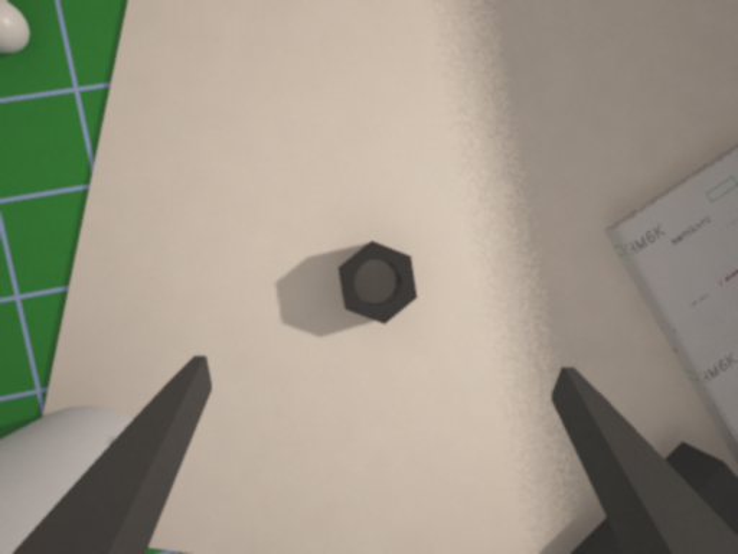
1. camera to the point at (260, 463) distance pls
24.2 centimeters
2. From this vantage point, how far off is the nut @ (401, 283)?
22.8 centimeters
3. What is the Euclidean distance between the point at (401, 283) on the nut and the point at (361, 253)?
2.7 centimeters
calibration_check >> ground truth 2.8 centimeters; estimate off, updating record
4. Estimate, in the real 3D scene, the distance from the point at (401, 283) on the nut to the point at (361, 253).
2.8 centimeters
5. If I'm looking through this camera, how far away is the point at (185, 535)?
24.9 centimeters
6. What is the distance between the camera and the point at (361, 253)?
23.4 centimeters
